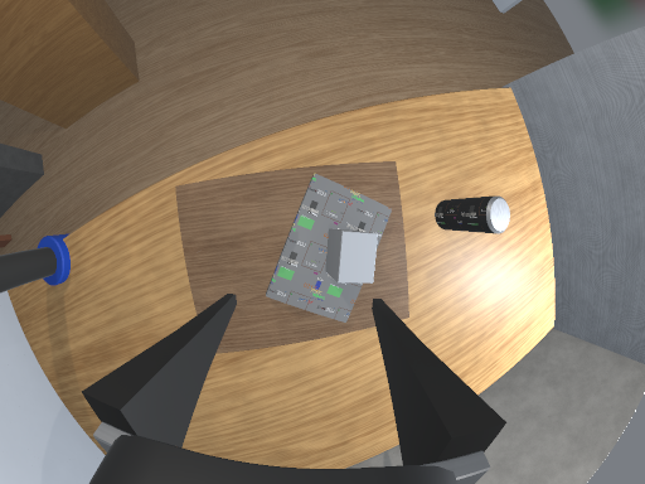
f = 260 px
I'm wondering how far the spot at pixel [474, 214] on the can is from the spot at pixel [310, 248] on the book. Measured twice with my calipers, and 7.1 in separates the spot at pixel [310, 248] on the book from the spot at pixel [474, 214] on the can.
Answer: 7.1 in
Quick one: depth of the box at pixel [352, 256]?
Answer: 9.1 in
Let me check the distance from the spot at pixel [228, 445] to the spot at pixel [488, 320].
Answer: 18 in
